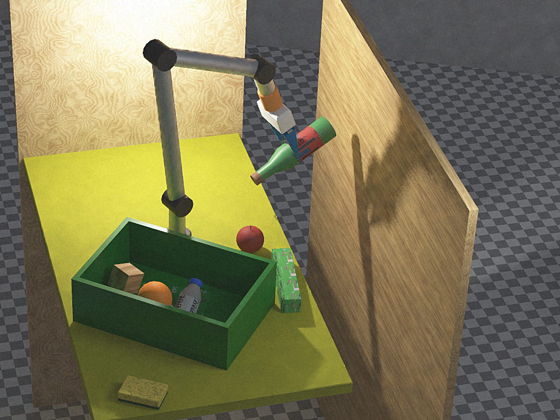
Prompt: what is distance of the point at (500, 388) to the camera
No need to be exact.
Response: approx. 5 metres

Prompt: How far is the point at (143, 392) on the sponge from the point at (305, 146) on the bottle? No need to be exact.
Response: approx. 0.8 metres

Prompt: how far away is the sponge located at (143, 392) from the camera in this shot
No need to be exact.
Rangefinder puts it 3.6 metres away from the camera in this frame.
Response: 3.6 metres

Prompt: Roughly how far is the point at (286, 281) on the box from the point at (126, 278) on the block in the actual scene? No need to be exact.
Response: approx. 0.4 metres

